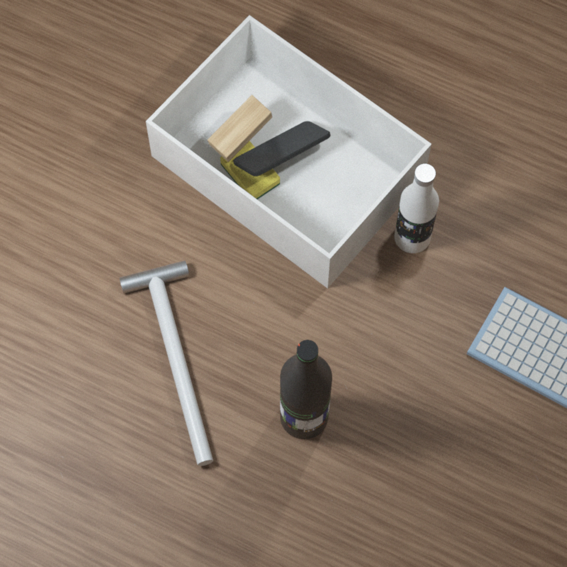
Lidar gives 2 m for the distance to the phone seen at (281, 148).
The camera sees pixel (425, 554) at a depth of 1.83 m.
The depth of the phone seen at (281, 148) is 2 m.
